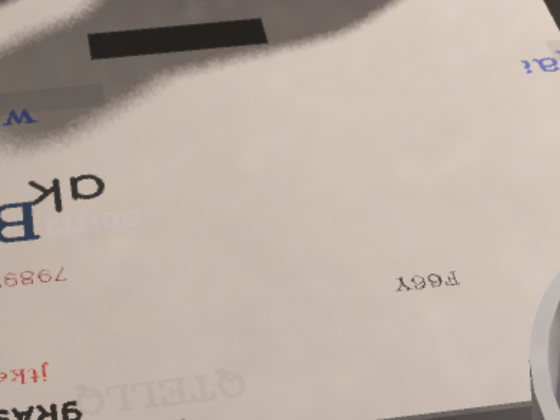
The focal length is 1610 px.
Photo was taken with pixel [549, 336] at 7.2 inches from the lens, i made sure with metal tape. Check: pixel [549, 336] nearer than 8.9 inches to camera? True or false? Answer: True.
